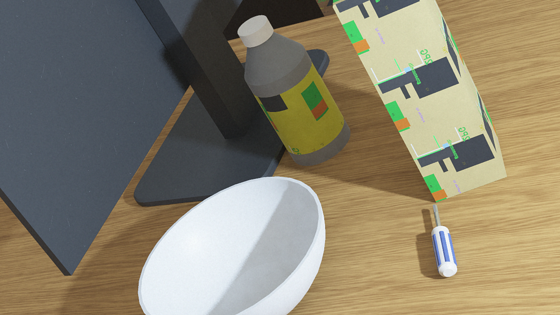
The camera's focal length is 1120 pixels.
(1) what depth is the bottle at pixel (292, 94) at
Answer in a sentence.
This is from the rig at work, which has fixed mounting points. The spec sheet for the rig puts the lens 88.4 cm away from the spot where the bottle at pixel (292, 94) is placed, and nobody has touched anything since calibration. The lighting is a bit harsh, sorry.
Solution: I'll go with the given 88.4 cm.
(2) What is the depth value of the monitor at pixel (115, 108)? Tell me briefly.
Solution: 89 cm.
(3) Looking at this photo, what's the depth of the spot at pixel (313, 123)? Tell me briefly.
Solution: Depth: 90.1 cm.
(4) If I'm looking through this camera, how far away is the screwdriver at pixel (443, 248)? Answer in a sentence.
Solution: The camera is 75.5 cm from the screwdriver at pixel (443, 248).
